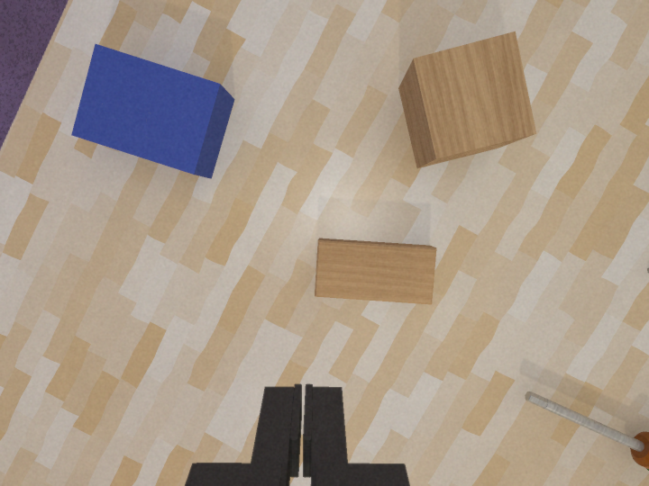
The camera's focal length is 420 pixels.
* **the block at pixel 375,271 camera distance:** 21 cm
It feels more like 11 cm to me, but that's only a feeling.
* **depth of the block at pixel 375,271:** 21 cm
